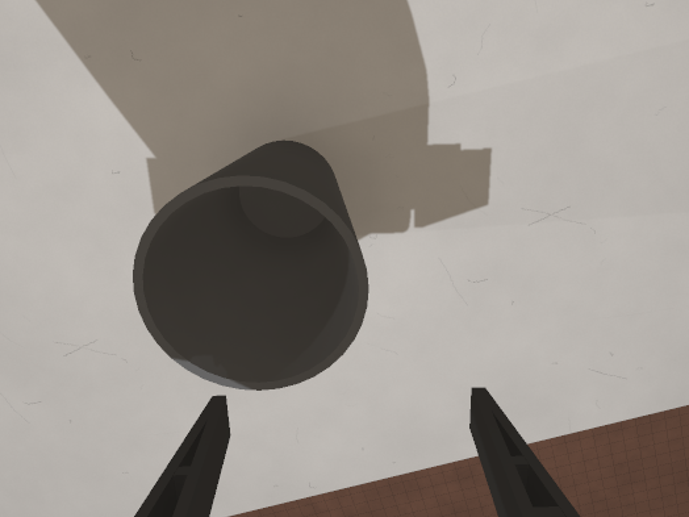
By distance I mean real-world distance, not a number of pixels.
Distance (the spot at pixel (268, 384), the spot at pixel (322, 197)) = 2.5 inches
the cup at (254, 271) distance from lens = 9.8 inches
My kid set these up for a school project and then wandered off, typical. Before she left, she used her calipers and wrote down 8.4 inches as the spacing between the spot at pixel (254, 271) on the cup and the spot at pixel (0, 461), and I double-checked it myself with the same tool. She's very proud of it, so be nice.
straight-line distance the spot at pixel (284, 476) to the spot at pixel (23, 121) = 9.2 inches
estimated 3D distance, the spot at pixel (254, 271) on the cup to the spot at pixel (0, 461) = 8.4 inches
